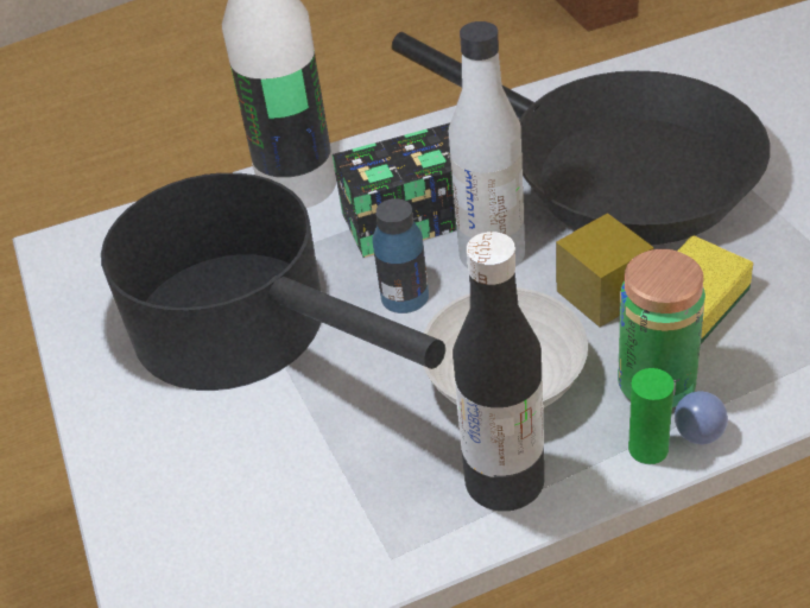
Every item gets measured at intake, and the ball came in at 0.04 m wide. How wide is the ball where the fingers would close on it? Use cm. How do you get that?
Actual size ≈ 4.0 cm (from the question)
There's nothing to calculate: the width is 4.0 cm.
